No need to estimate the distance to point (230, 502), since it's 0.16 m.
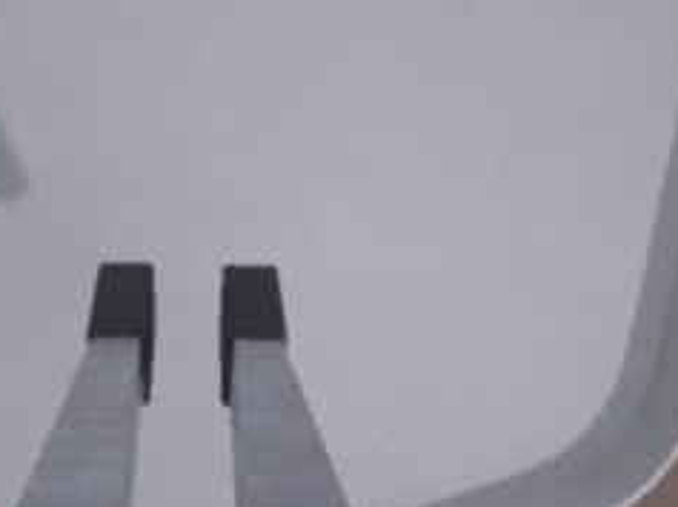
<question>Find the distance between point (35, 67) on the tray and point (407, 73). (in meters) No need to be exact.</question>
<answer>0.08</answer>
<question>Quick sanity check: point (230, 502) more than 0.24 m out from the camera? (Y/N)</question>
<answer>N</answer>
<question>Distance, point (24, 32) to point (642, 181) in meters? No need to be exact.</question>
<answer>0.16</answer>
